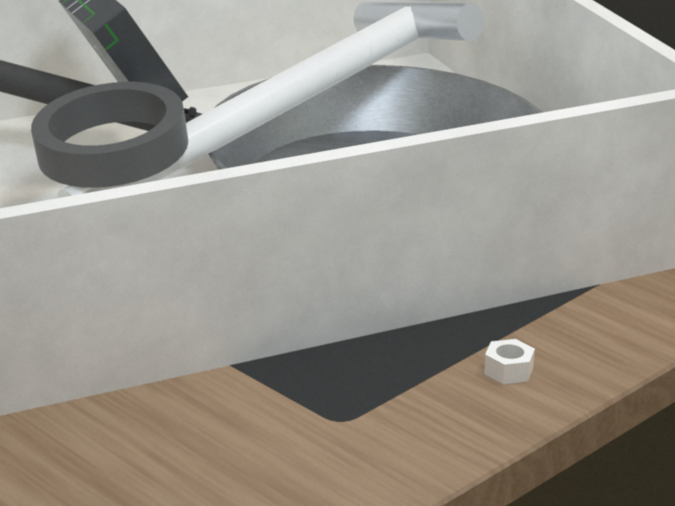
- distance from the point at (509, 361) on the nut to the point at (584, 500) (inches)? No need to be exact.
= 52
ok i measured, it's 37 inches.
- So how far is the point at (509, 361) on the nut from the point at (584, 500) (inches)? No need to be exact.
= 37
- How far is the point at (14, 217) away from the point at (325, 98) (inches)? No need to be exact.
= 12
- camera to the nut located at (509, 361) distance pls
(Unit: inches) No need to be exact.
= 29
